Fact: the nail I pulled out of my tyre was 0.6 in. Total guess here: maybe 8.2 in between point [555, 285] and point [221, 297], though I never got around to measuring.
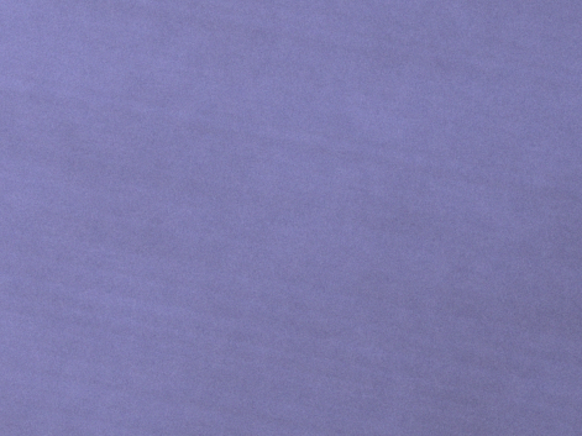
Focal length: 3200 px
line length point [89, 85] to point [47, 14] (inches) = 0.6
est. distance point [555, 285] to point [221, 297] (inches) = 2.2
